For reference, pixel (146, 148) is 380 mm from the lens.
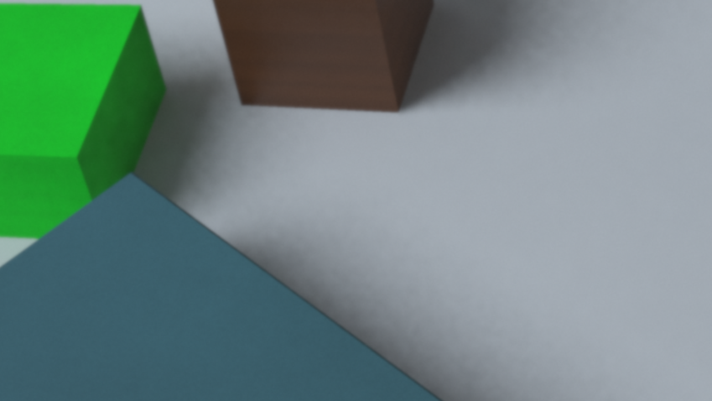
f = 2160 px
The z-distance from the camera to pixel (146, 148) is 380 mm.
